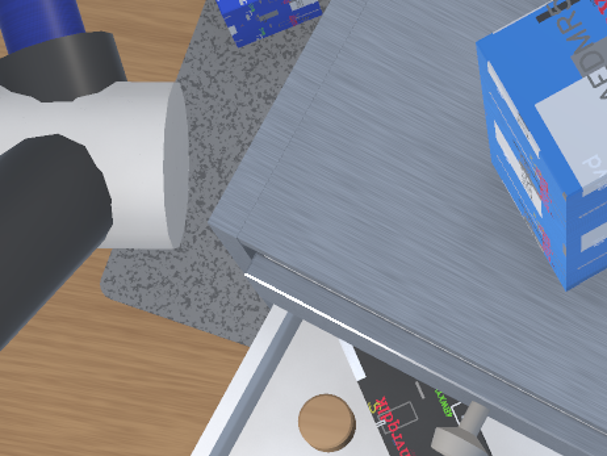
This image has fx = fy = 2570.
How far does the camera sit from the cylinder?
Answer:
Seen from the camera, the cylinder lies at a depth of 1.31 m.
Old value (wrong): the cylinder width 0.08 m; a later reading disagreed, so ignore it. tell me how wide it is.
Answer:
In reality, the cylinder is 0.03 m wide.
